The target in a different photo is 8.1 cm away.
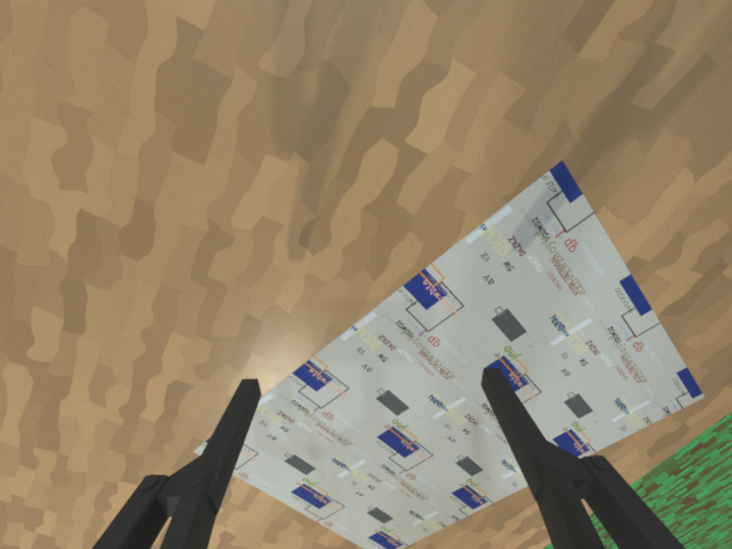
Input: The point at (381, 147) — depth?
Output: Roughly 14.8 cm
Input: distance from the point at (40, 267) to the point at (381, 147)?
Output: Roughly 19 cm
